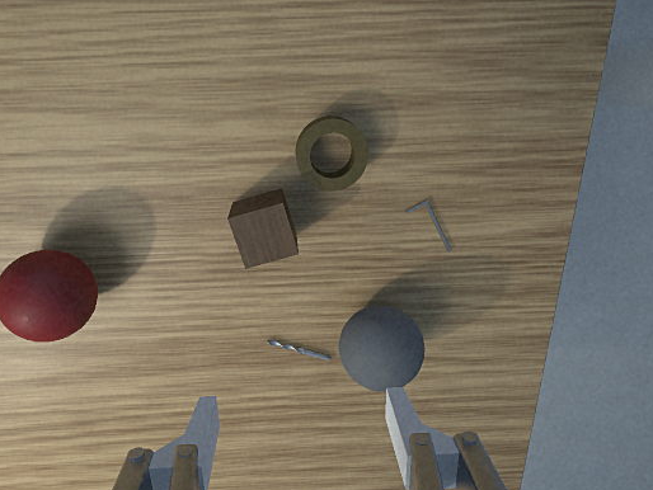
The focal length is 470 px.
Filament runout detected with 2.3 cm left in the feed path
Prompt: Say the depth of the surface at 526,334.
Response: 42.7 cm.

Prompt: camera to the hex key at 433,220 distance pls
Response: 37.5 cm.

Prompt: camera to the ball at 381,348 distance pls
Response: 34.5 cm.

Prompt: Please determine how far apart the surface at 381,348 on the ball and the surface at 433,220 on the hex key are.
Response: 10.8 cm.

